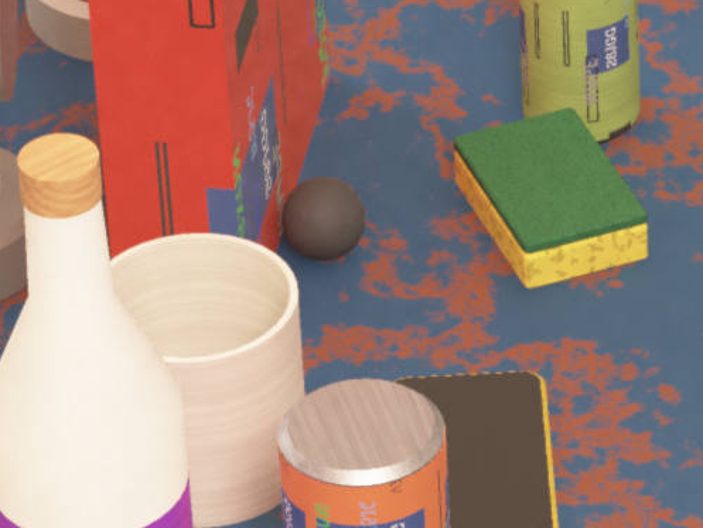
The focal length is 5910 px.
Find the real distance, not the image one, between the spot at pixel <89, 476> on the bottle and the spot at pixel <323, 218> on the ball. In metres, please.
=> 0.4
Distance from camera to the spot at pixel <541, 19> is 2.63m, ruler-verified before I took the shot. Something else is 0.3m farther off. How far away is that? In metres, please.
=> 2.93
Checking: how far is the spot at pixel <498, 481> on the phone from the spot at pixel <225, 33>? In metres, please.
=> 0.22
